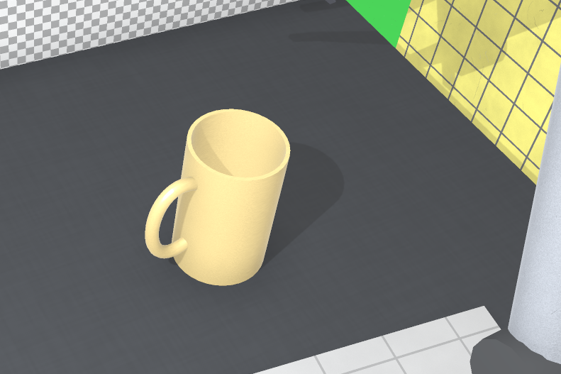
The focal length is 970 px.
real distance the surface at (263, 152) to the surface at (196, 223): 76 mm
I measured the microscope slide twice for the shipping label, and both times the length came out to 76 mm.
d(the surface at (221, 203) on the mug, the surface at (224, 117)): 72 mm
